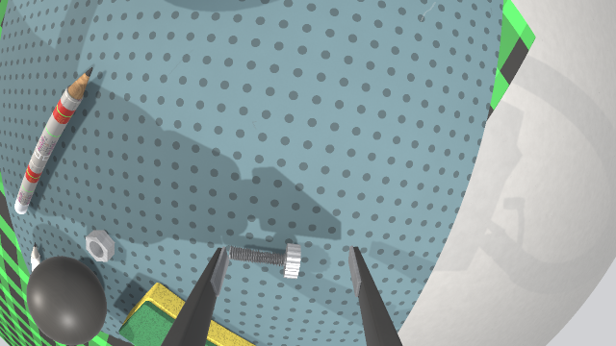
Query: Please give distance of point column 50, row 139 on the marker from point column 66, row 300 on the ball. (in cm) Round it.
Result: Approximately 10 cm
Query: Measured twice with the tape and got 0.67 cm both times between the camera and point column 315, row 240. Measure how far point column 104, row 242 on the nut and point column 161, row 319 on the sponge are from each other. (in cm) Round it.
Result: Approximately 6 cm
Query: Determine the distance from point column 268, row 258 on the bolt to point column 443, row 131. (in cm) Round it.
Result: Approximately 12 cm
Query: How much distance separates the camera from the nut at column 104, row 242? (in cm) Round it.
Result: Approximately 13 cm
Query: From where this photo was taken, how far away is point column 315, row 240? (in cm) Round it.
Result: 0.67 cm can't be right. It looks like about 14 cm.
